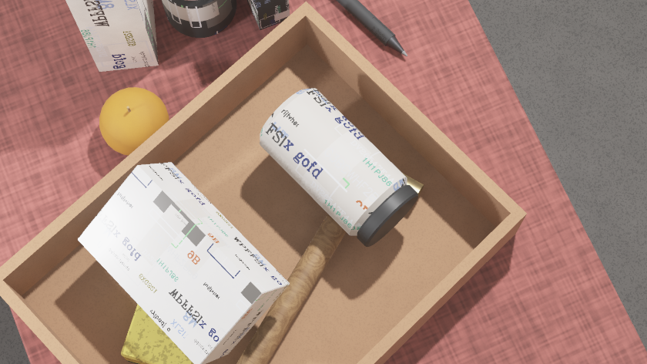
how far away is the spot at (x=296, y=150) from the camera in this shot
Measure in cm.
117.7 centimeters
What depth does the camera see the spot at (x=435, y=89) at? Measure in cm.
129.5 centimeters
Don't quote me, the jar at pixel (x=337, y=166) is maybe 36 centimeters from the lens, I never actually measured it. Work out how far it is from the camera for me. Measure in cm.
116.6 centimeters
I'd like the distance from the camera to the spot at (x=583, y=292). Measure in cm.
123.3 centimeters
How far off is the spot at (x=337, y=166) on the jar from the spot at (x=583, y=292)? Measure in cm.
28 centimeters
